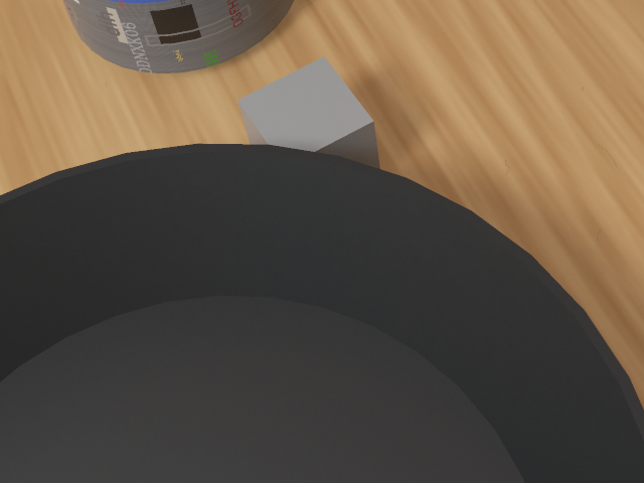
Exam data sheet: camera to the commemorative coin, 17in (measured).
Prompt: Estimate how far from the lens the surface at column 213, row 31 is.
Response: 16in.

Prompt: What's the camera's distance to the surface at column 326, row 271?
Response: 14in.

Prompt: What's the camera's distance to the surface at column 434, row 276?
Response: 13in.

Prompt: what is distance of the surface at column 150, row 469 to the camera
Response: 13in.

